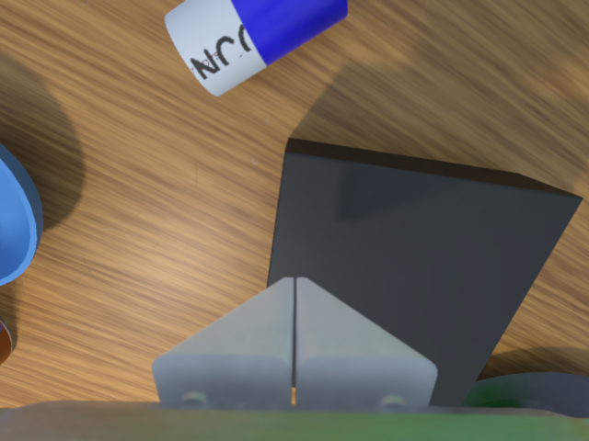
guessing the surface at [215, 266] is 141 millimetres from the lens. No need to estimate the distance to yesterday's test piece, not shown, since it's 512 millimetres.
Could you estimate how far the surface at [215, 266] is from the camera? About 180 millimetres.
